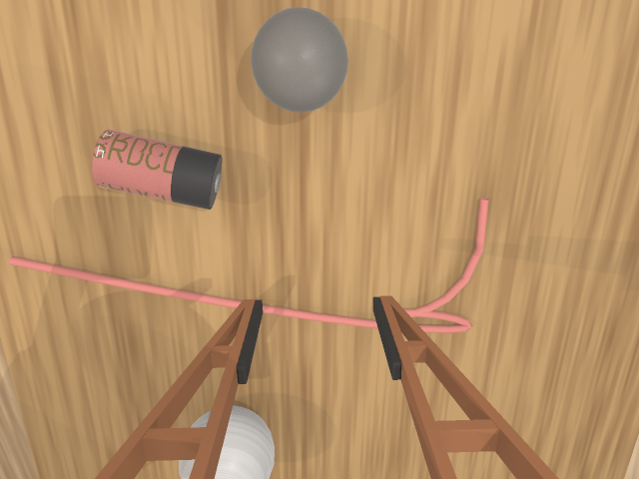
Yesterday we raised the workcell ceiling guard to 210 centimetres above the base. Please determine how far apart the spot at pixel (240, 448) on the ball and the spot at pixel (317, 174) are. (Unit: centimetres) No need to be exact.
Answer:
14
